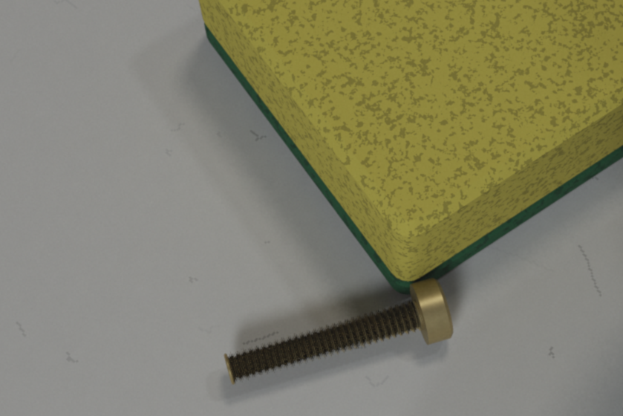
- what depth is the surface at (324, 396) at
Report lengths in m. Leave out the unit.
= 0.26
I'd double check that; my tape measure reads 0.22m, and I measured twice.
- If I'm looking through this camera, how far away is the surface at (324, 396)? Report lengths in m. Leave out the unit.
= 0.22
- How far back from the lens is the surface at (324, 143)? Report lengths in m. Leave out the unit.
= 0.21
